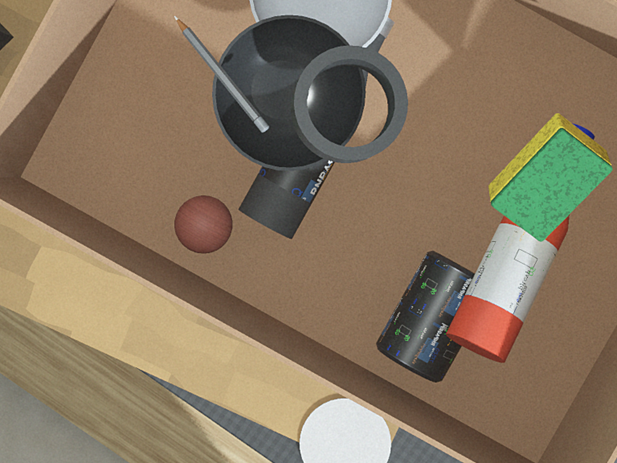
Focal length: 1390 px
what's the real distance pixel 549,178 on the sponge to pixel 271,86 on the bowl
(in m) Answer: ~0.27 m
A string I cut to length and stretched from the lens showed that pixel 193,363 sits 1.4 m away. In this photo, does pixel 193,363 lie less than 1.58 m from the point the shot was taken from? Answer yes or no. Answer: yes
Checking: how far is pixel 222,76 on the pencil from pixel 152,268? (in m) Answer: ~0.19 m
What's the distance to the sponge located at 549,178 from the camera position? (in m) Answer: ~1.21 m
